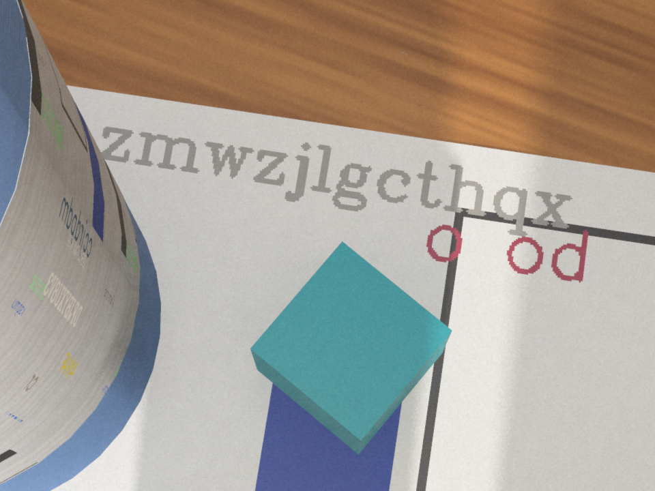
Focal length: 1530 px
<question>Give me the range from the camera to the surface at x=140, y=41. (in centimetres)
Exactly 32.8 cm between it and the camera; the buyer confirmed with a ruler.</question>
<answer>32.8 cm</answer>
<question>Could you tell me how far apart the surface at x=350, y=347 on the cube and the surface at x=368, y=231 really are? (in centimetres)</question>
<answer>Around 4 cm</answer>
